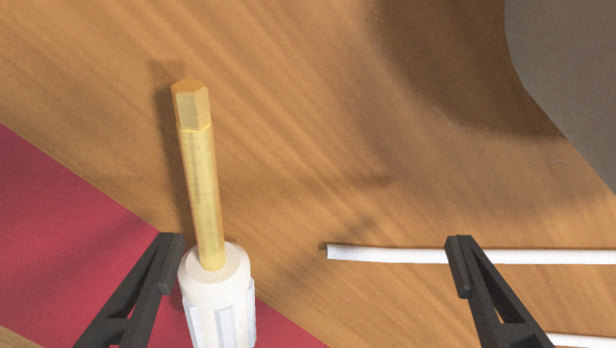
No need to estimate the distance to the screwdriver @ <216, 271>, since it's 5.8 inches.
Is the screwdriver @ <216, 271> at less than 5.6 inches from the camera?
Nope.

